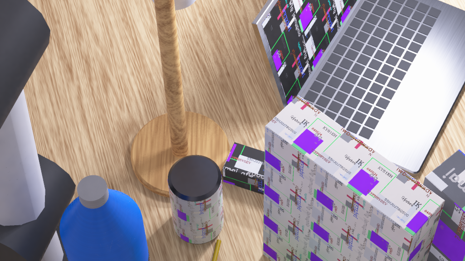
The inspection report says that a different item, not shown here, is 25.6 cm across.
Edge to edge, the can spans 6.4 cm.
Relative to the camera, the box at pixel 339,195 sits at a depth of 109.3 cm.
